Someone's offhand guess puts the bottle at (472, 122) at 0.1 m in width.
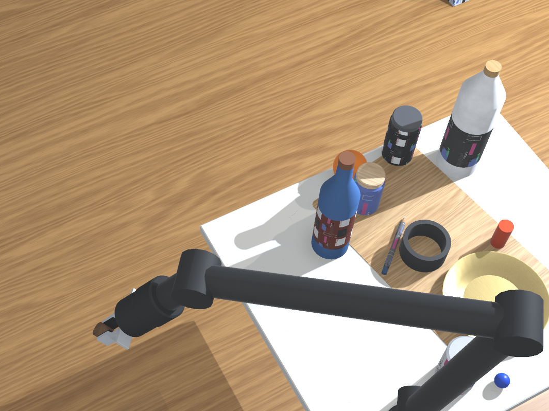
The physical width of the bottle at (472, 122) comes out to 0.09 m.
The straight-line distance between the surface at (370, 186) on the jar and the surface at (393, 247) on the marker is 0.14 m.
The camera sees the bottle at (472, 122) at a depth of 1.75 m.
